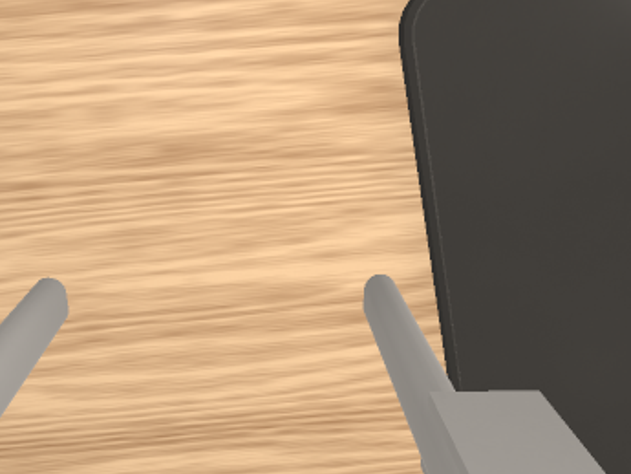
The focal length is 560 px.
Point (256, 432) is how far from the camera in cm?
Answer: 17.2
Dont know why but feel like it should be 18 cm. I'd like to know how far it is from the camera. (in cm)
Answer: 17.2
